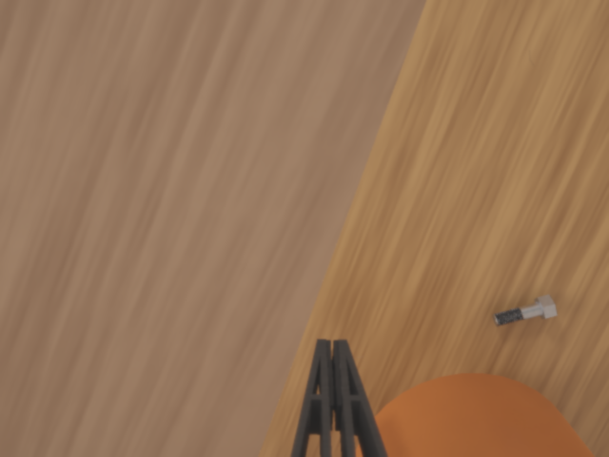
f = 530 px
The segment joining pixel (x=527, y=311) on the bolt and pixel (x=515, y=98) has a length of 7.5cm.
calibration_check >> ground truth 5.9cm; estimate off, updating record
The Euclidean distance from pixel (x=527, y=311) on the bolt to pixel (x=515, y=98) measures 5.9cm.
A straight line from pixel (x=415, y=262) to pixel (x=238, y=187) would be 5.4cm long.
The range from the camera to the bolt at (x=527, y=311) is 15.1cm.
